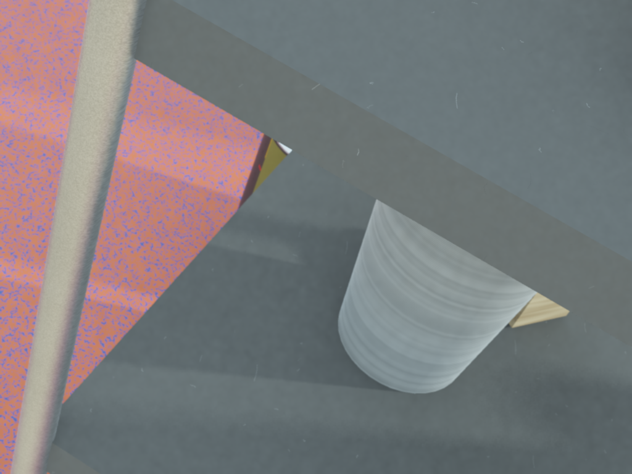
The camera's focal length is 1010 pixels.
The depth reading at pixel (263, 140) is 0.568 meters.
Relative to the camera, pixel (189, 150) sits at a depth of 0.698 meters.
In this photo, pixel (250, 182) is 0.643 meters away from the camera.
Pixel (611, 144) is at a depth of 0.226 meters.
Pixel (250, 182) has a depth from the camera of 0.643 meters.
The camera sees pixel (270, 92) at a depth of 0.215 meters.
